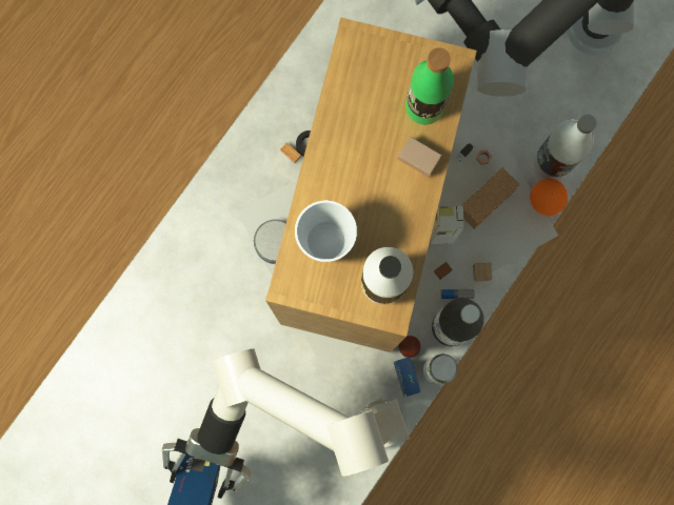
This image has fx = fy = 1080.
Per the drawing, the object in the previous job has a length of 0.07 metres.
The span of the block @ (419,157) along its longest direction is 0.06 metres.
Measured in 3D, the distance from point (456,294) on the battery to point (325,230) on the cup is 0.52 metres.
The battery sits 2.09 metres from the camera.
